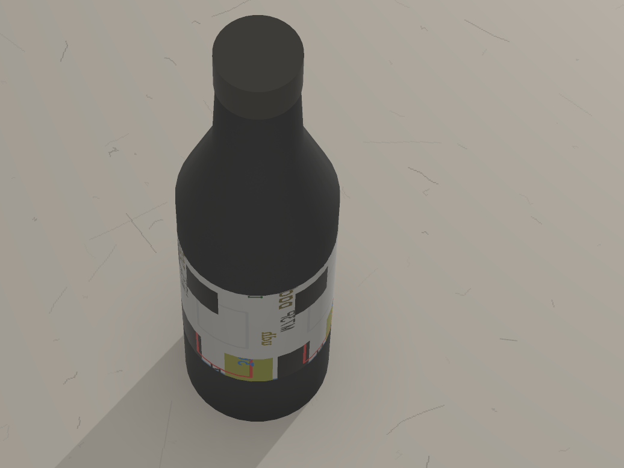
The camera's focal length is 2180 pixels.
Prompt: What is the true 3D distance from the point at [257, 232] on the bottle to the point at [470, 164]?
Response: About 8.5 inches.

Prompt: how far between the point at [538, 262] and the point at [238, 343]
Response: About 6.5 inches.

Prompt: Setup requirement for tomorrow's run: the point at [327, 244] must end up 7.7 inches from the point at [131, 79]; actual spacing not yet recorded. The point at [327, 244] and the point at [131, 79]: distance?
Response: About 8.5 inches.

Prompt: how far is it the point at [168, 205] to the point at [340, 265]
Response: About 3.1 inches.

